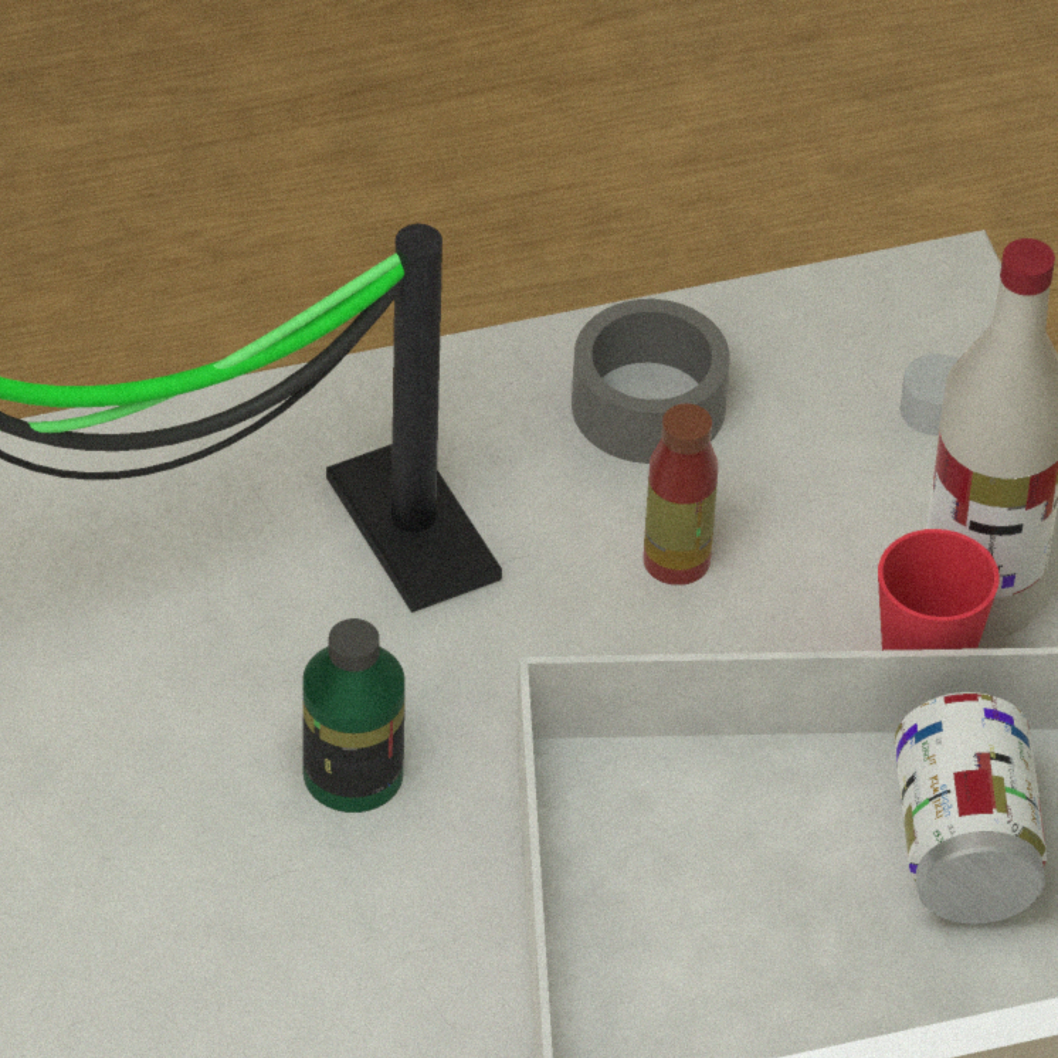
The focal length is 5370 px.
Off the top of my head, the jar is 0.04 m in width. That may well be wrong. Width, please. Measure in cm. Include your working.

Distance from the camera ≈ 314.6 cm
Opposite edges: (904, 816), (1039, 799)
Span in pixels = √((1039 - 904)² + (816 - 799)²) = 136 px
Actual span = distance from the camera × span in pixels / focal length = 314.6 × 136 / 5370 = 8.0 cm
